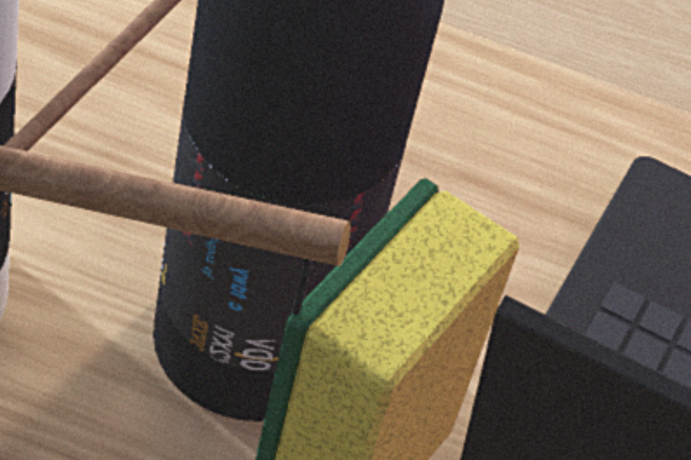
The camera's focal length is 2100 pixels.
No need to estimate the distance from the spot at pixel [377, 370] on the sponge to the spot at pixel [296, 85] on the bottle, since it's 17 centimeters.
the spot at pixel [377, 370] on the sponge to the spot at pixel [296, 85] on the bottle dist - 17 centimeters
